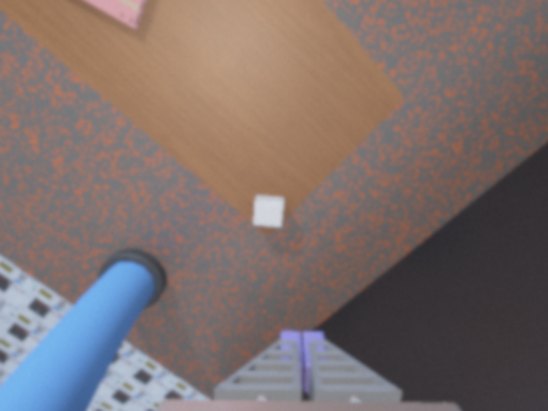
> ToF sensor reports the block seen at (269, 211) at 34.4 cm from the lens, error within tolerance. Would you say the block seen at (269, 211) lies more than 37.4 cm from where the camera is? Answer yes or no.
no
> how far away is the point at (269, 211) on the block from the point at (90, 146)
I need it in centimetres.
about 18.1 cm
